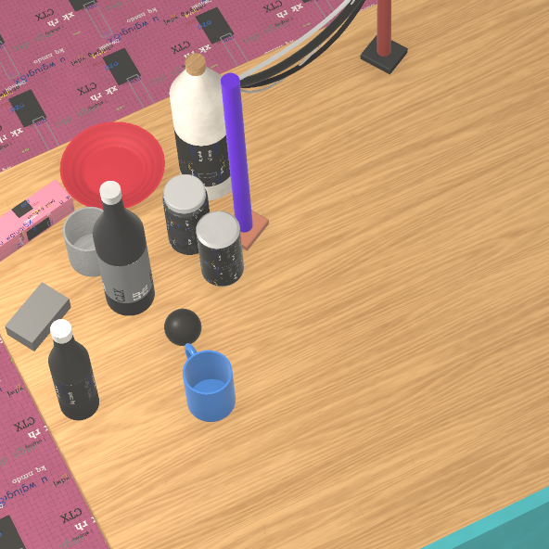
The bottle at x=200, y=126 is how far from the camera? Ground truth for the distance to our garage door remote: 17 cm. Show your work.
Real size ≈ 7.7 cm
Edge pixels: (174, 129), (225, 124)
Size in pixels = √((225 - 174)² + (129 - 124)²) = 51 px
Focal length ≈ 2260 px
Distance = focal length · real size / size in pixels = 2260 · 7.7 / 51 = 341.2 cm
